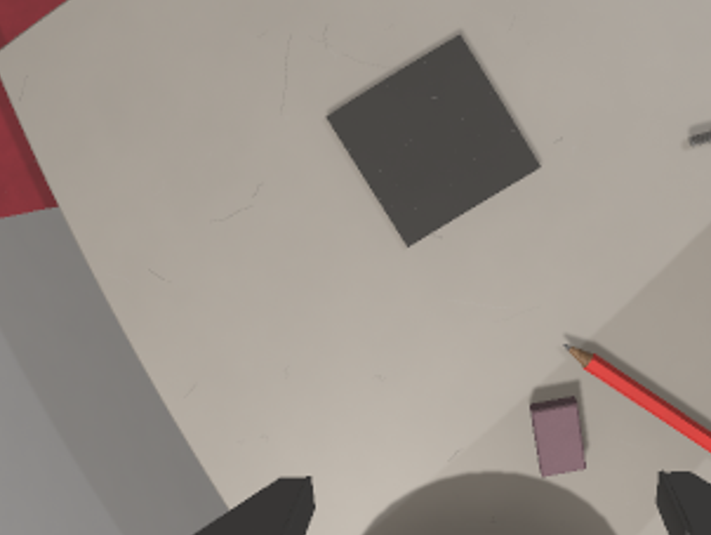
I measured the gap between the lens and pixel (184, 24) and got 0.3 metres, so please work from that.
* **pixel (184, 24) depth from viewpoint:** 0.3 metres
